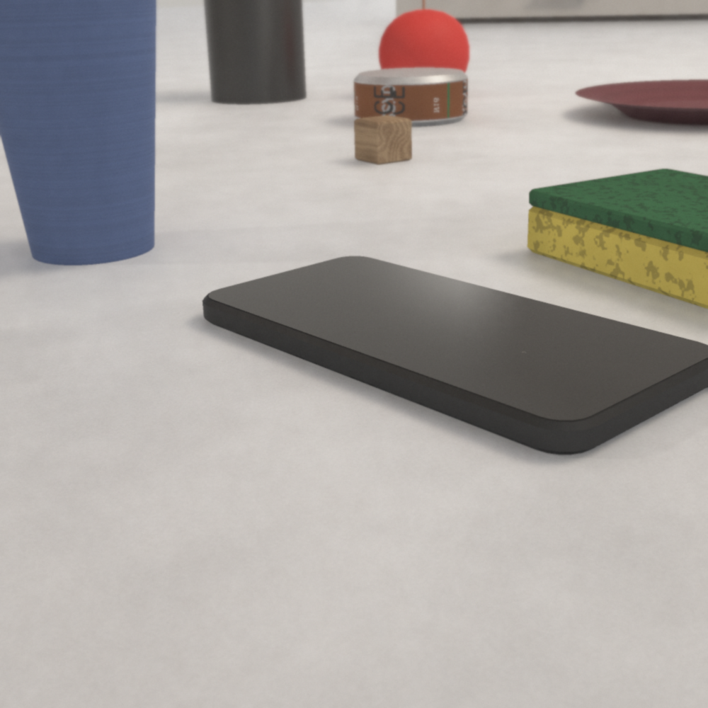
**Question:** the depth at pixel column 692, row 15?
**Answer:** 211.2cm.

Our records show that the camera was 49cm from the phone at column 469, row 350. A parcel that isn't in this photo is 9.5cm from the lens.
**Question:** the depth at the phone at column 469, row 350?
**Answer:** The stated value is 49cm.

